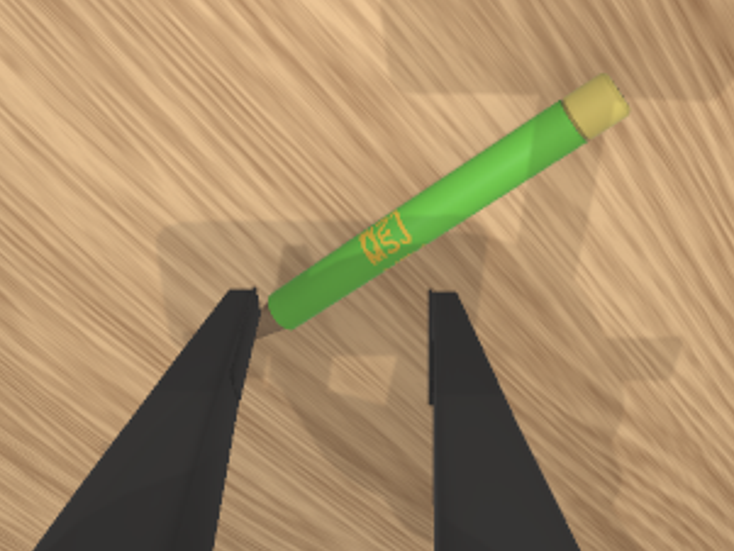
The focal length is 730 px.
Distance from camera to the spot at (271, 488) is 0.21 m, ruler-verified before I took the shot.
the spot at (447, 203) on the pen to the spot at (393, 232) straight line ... 0.012 m
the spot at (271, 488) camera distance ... 0.21 m
